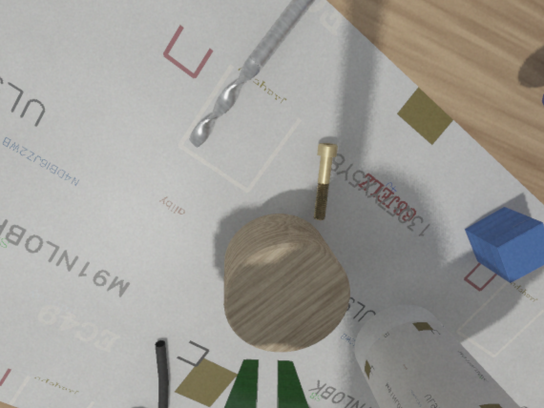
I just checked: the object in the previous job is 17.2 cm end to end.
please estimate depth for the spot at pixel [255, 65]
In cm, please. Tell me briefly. Depth: 14 cm.
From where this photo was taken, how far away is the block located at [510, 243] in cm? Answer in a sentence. It's 16.3 cm away.
